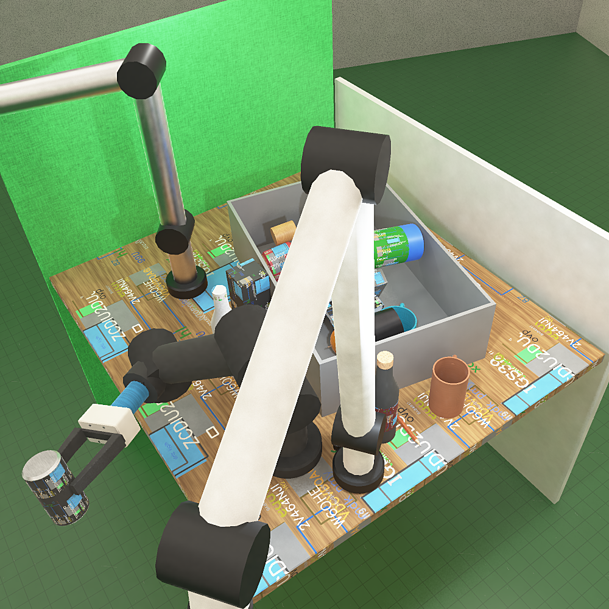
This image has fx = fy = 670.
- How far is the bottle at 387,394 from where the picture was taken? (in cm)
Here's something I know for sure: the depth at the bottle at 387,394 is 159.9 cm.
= 159.9
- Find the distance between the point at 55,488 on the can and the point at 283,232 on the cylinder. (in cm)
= 105.3
